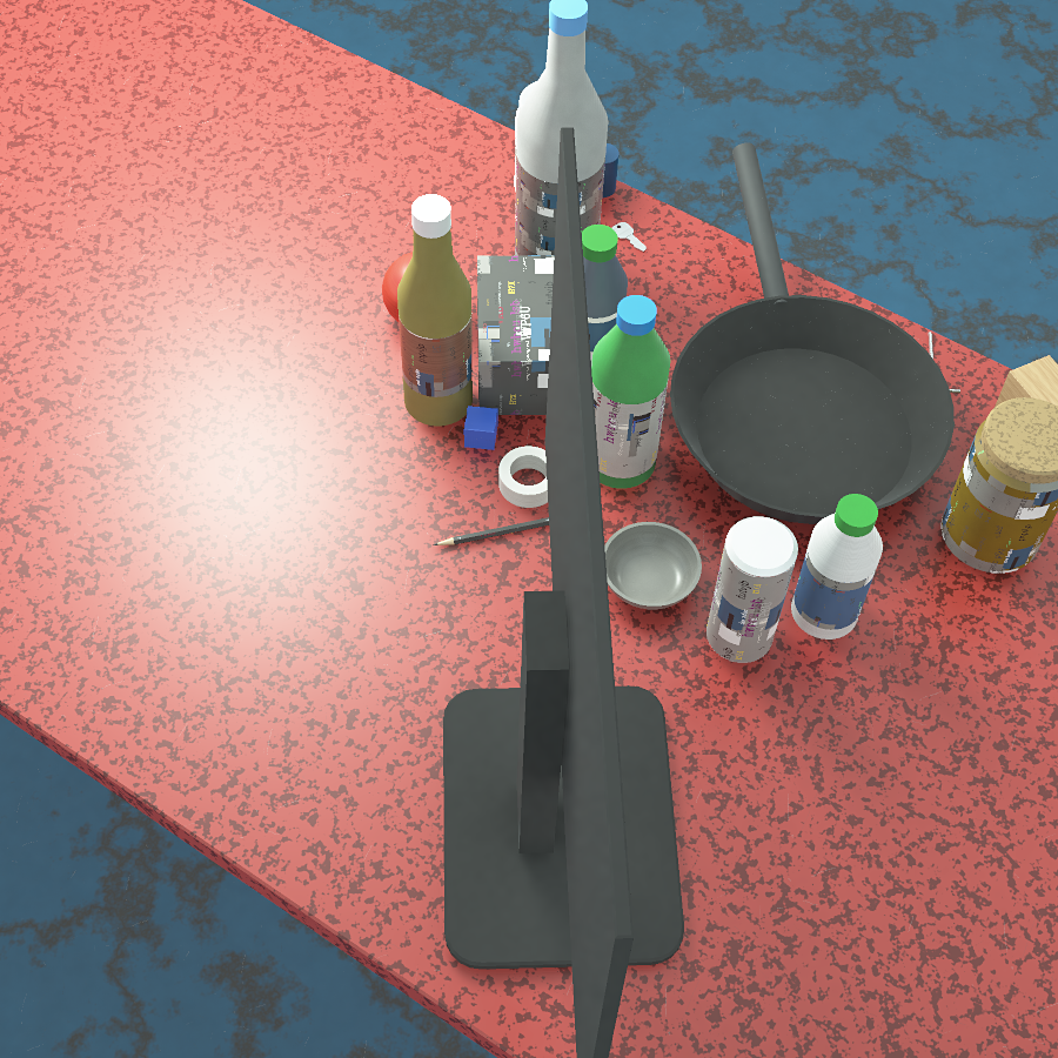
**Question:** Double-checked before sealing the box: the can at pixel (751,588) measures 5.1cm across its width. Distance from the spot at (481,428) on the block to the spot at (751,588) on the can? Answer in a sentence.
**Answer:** It comes to 30.5cm.

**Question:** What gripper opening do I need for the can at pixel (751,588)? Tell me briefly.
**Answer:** 5.1cm

